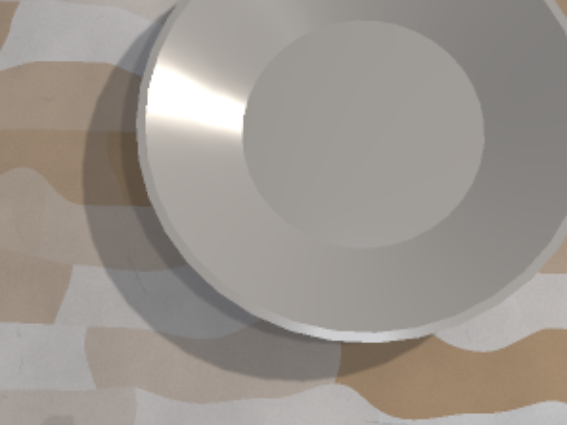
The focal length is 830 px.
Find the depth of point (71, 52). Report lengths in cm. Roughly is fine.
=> about 30 centimeters
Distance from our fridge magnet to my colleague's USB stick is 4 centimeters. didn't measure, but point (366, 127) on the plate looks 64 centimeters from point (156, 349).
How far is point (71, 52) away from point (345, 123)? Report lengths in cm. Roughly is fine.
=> about 10 centimeters
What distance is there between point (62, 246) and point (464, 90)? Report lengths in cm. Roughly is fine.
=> about 15 centimeters
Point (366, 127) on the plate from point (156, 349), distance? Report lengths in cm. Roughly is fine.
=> about 10 centimeters
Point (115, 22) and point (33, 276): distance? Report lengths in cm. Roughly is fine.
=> about 10 centimeters
